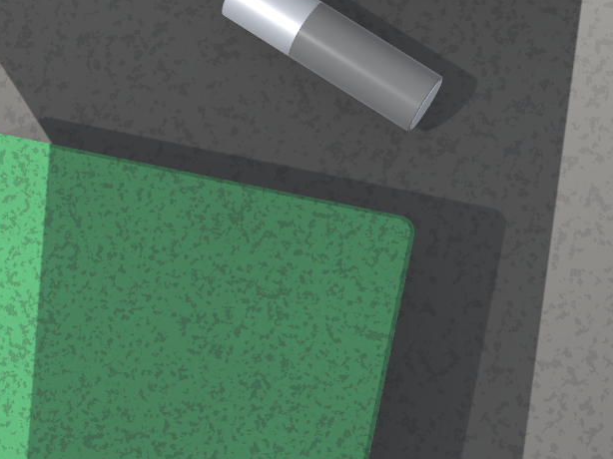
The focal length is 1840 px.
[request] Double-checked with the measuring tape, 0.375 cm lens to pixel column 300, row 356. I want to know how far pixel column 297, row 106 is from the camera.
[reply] 0.414 meters
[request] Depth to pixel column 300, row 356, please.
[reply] 0.375 cm can't be right. It looks like about 0.375 meters.
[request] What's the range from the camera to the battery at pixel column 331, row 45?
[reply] 0.402 meters
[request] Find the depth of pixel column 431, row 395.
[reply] 0.401 meters
